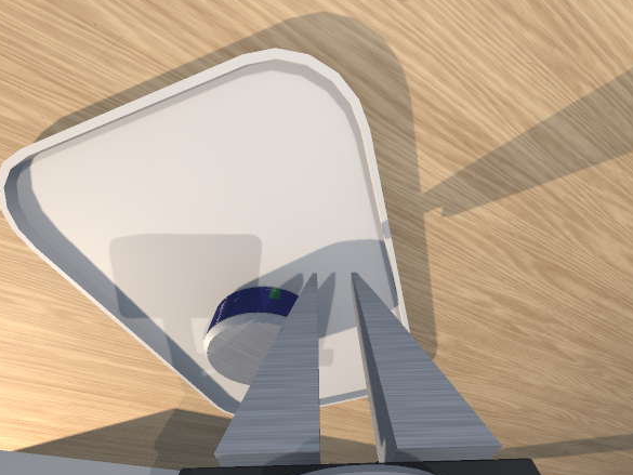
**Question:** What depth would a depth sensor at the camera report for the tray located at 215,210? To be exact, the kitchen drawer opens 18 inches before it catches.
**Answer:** 6.2 inches

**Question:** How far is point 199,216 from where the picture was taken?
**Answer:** 6.3 inches

